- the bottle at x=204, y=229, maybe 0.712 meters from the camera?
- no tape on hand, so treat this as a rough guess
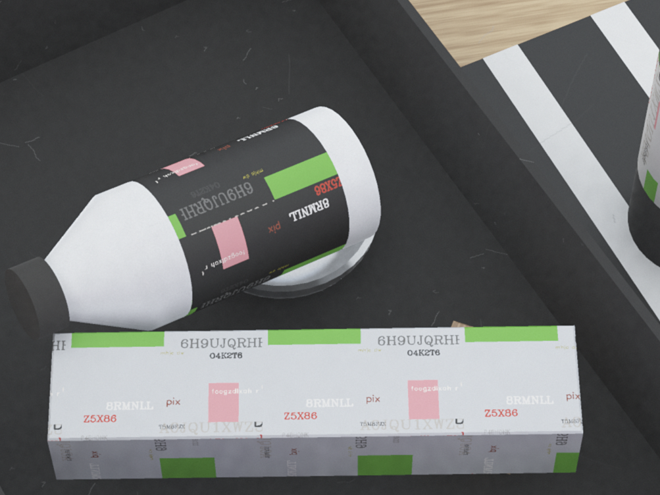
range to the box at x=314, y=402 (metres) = 0.907
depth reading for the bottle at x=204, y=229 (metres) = 0.922
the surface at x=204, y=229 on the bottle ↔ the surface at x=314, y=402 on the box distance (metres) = 0.081
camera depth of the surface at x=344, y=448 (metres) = 0.909
